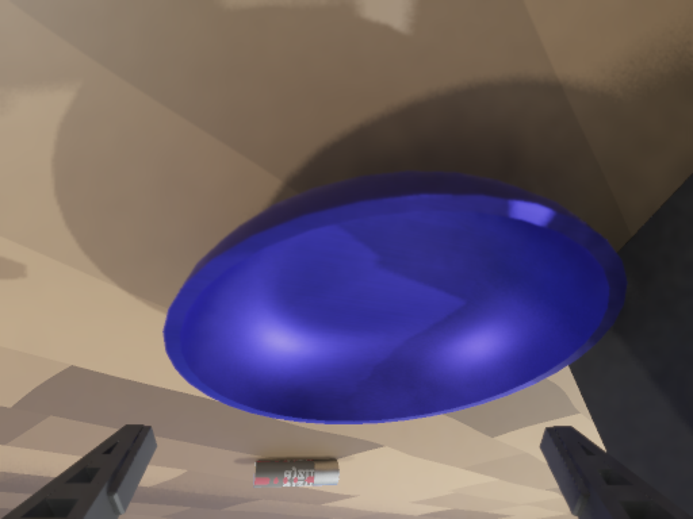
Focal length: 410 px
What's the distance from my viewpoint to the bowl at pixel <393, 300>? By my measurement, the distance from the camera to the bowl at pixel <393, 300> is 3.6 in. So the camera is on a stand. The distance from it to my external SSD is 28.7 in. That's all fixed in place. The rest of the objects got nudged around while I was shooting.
3.6 in
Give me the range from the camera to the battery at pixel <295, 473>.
7.8 in
